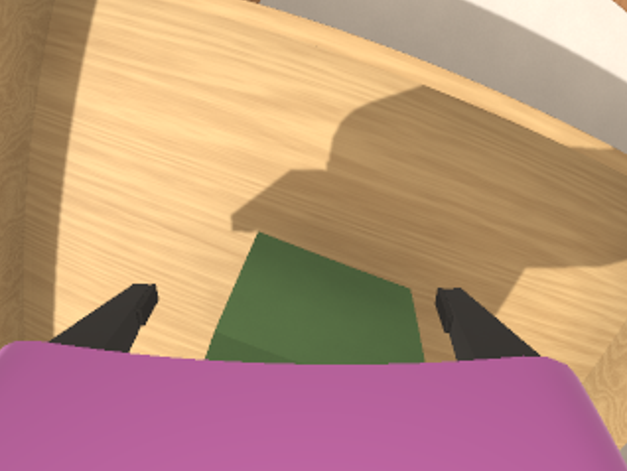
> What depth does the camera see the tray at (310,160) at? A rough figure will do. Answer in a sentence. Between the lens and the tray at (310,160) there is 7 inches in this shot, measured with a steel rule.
It's 7 inches away.
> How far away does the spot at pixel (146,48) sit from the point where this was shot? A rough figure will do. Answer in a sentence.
It's 6 inches away.
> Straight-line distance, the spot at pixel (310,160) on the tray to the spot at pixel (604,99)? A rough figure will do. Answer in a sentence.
I get 5 inches.
